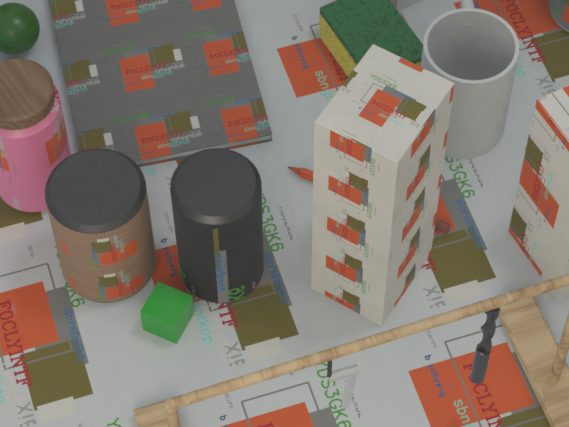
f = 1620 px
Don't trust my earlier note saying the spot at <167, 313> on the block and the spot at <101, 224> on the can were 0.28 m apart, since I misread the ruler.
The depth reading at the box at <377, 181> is 1.08 m.
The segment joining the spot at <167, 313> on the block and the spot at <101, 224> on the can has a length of 0.1 m.
